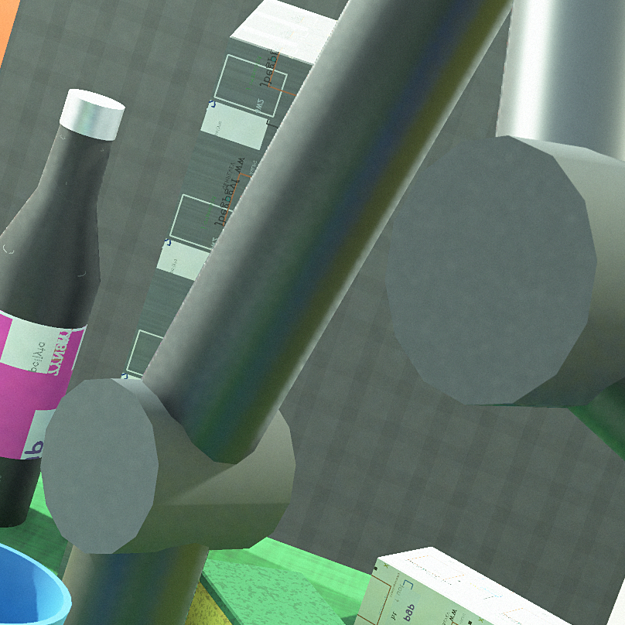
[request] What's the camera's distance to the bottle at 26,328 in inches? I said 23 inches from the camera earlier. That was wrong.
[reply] Close to 47.1 inches.
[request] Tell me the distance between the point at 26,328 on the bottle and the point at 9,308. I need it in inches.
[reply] 0.5 inches or so.
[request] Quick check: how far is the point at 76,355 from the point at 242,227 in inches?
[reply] ~12.7 inches
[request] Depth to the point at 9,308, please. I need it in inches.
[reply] It's about 47.1 inches away.
